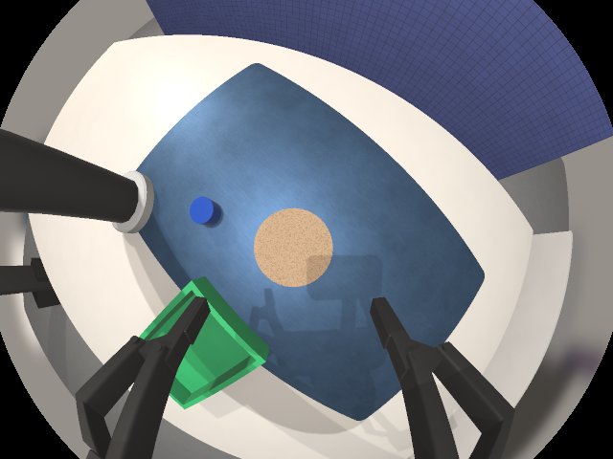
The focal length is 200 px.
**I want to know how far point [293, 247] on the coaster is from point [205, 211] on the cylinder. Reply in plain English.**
About 105 mm apart.

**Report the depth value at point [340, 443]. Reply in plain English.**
The depth is 201 mm.

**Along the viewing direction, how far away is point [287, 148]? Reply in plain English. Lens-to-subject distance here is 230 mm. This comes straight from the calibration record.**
I'll go with the given 230 mm.

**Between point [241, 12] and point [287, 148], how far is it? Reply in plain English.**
586 mm

